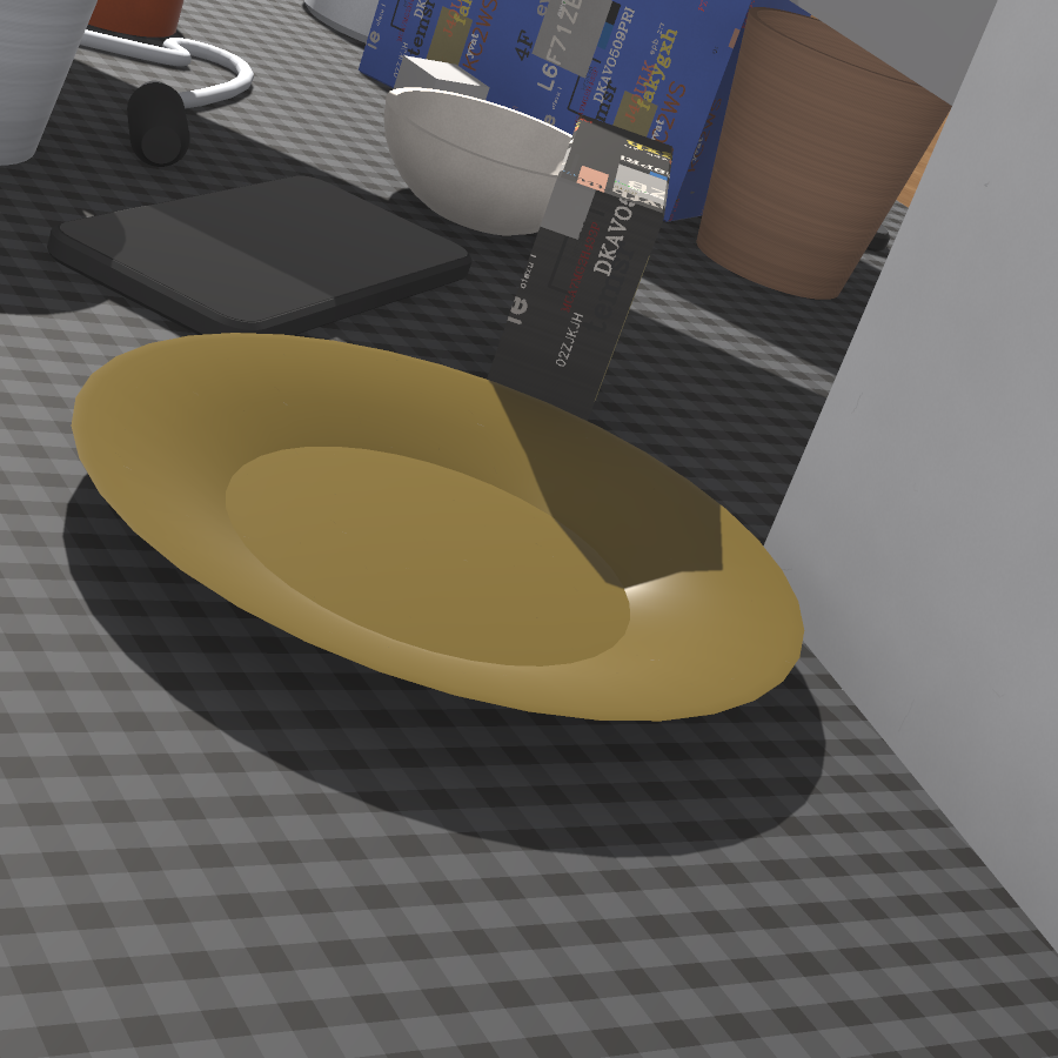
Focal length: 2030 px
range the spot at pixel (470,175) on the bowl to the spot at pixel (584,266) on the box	16.9 cm
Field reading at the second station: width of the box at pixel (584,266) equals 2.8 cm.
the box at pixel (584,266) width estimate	2.8 cm
